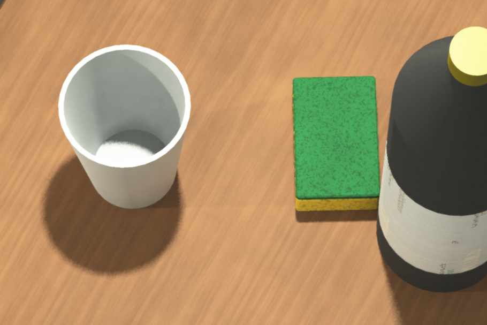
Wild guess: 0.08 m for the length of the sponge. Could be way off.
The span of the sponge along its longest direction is 0.09 m.
